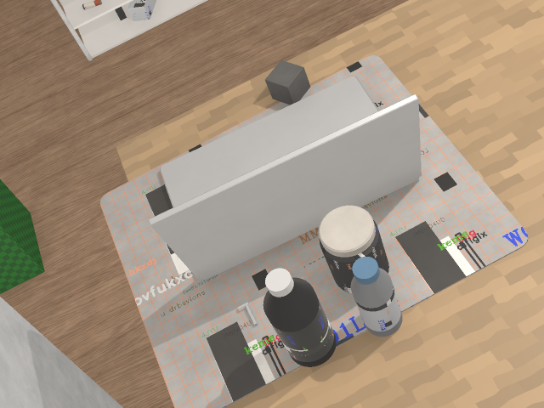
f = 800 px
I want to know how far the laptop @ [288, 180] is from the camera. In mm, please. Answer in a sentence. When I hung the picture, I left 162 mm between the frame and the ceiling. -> It's about 972 mm away.
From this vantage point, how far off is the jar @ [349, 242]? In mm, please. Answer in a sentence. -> Its depth is about 968 mm.
